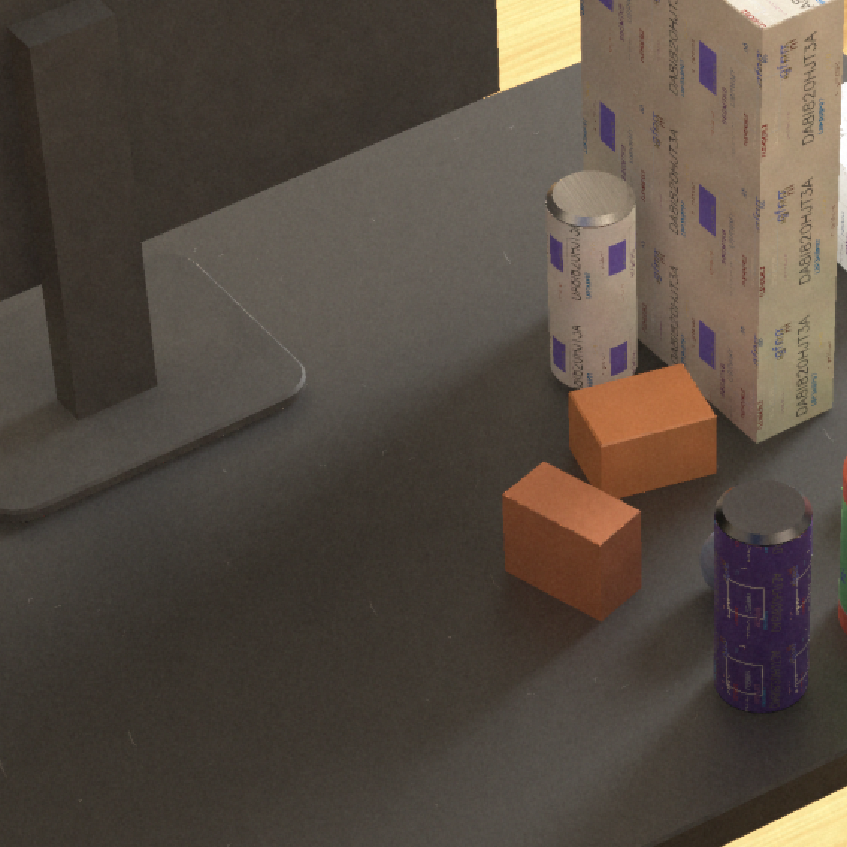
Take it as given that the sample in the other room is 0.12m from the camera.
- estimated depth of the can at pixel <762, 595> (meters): 2.25
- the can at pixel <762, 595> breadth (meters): 0.05
